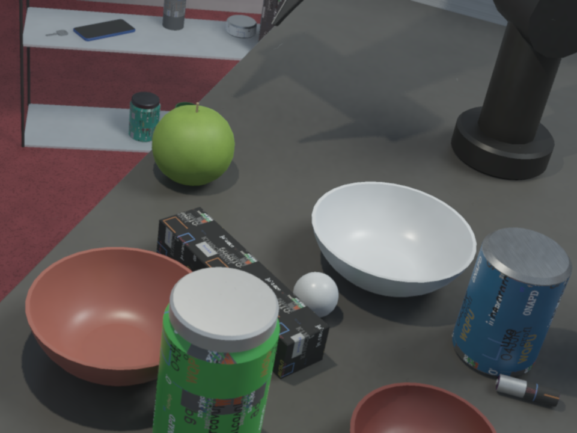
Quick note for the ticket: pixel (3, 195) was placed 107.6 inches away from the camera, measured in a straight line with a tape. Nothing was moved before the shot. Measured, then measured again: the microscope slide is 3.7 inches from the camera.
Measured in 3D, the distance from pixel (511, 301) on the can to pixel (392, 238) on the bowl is 8.9 inches.
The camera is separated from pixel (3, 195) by 107.6 inches.
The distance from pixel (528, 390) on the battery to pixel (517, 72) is 17.1 inches.
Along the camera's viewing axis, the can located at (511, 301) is 33.8 inches out.
